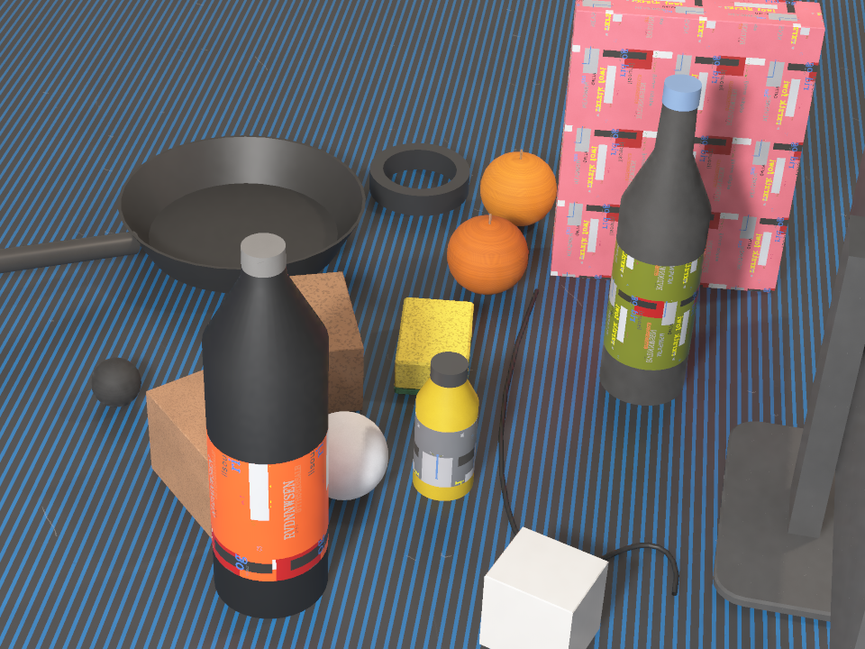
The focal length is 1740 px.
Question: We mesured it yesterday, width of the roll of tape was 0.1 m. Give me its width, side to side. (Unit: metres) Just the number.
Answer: 0.1

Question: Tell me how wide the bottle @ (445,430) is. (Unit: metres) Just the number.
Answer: 0.05

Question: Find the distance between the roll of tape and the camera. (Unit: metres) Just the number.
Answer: 1.73

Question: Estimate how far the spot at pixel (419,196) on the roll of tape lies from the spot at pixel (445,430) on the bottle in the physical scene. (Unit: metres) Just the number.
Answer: 0.42

